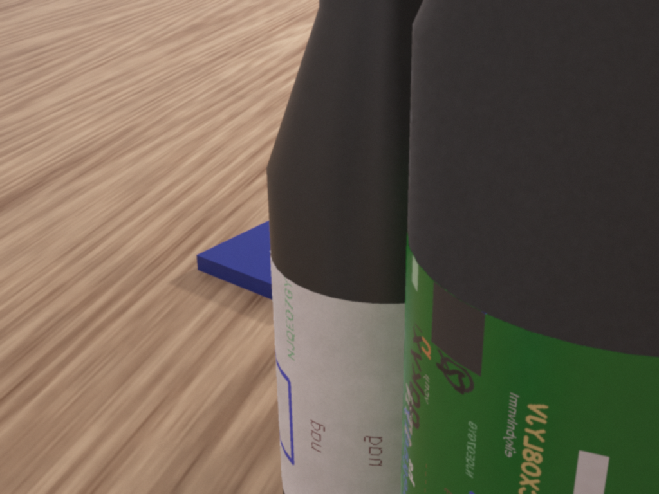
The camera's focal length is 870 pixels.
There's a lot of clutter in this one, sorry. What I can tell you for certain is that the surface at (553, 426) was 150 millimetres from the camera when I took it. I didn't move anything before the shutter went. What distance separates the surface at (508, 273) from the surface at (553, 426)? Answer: approx. 29 millimetres
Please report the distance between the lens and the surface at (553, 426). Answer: 150 millimetres
